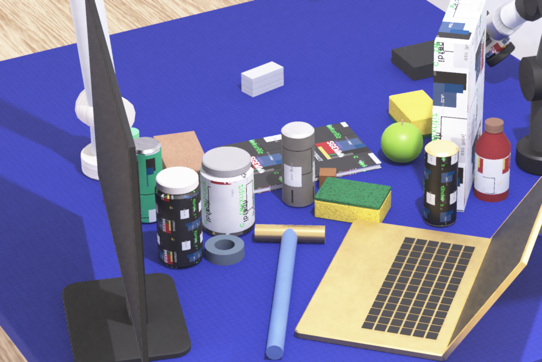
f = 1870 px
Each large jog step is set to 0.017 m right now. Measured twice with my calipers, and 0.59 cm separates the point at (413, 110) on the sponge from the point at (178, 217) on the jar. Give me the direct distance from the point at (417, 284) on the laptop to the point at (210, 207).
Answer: 0.36 m
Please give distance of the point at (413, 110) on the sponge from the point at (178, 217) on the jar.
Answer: That 0.59 cm doesn't fit this picture. I'd estimate 0.59 m.
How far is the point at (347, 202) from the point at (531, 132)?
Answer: 0.36 m
